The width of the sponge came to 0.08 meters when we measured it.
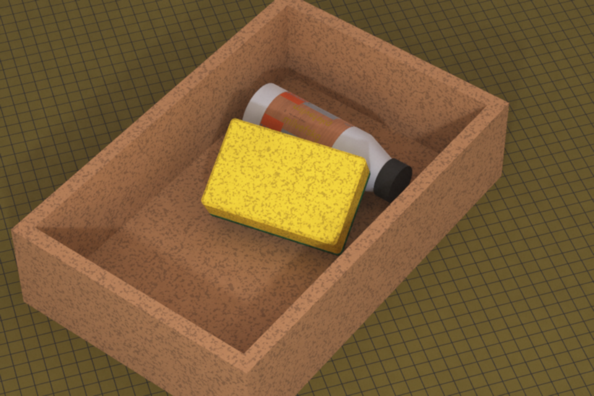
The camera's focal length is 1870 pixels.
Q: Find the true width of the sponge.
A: 0.08 meters wide.
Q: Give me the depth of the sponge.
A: 1.49 meters.
